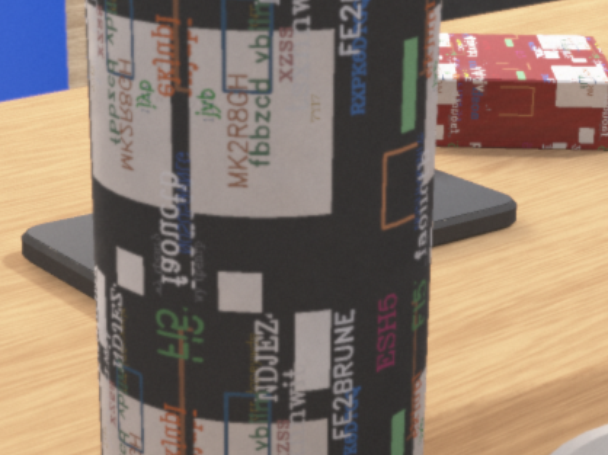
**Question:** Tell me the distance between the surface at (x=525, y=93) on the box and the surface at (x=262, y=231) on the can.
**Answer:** 32.6 centimeters

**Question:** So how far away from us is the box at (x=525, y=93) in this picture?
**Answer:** 59 centimeters

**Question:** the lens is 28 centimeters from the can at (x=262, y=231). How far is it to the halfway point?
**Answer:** 14 centimeters

